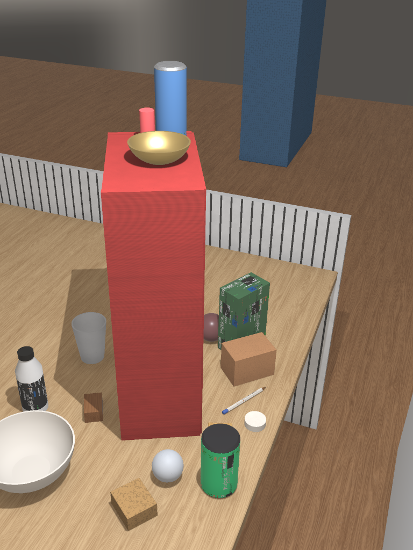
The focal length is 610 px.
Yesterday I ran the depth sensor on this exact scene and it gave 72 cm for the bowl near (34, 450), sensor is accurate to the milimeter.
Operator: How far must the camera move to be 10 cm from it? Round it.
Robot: 62 cm
